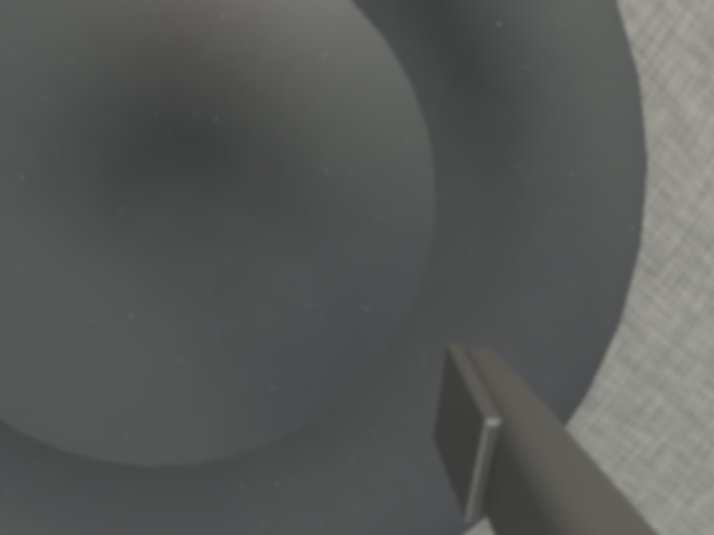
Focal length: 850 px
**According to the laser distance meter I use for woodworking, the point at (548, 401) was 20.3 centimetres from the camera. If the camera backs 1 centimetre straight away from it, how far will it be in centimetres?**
21.3 centimetres

